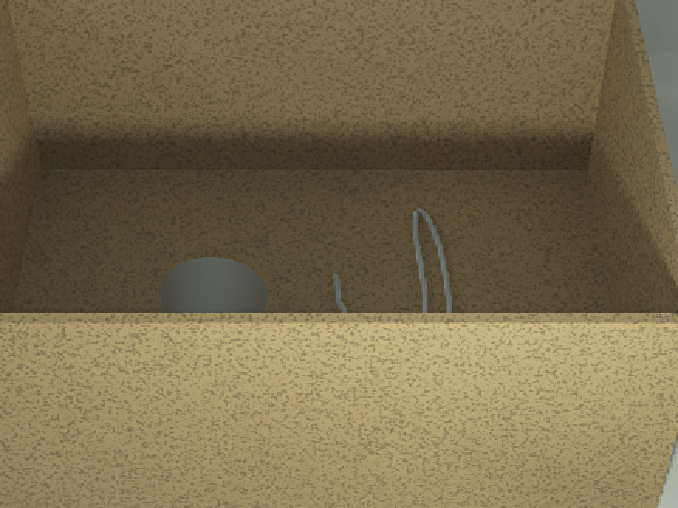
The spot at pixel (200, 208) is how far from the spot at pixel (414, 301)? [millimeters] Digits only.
169
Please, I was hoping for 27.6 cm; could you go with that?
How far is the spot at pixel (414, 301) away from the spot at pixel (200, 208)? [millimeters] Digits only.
169
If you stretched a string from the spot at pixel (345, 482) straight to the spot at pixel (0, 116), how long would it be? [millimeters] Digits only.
320
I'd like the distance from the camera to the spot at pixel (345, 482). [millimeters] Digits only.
820
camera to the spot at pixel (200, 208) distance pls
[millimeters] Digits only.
1022
